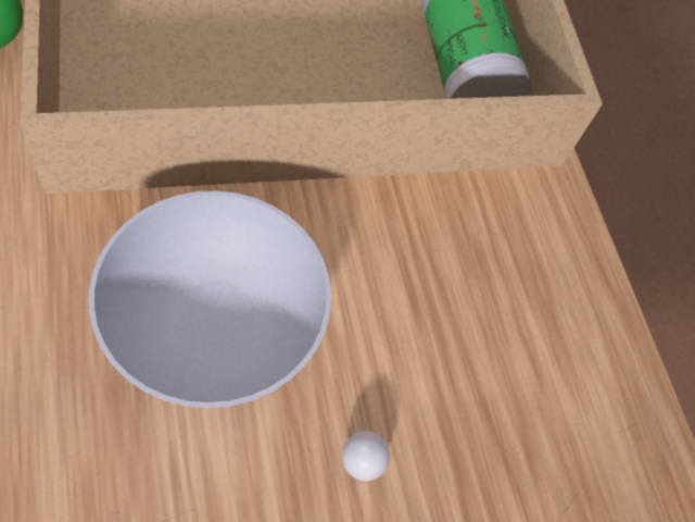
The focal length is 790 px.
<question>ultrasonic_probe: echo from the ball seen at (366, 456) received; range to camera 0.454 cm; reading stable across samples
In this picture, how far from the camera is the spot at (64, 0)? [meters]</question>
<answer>Approx. 0.614 m</answer>
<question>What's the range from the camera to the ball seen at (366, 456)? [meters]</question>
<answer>0.454 cm can't be right. It looks like about 0.454 m.</answer>
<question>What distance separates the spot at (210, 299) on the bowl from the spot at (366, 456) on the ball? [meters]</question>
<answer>Approx. 0.145 m</answer>
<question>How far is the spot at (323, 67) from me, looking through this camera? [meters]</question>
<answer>Approx. 0.618 m</answer>
